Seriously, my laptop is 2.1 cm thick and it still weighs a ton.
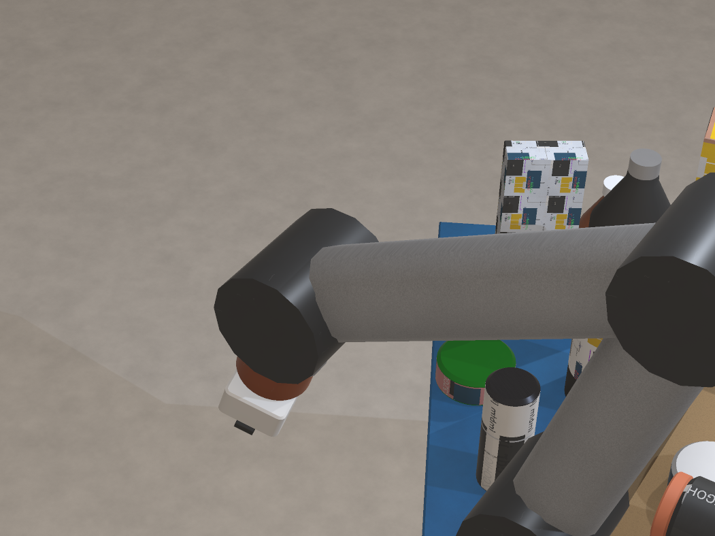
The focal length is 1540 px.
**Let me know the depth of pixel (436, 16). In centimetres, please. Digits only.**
399.1

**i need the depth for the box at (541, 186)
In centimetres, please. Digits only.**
172.3

